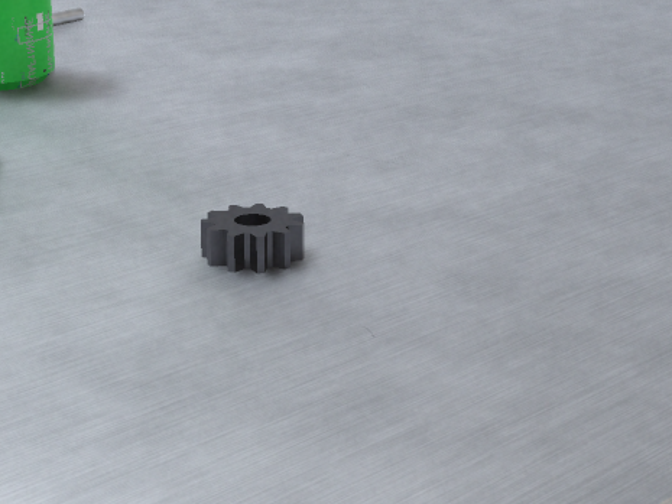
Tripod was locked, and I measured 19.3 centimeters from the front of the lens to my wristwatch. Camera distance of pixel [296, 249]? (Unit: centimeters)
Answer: 65.7 centimeters.
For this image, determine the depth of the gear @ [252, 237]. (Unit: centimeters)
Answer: 64.2 centimeters.
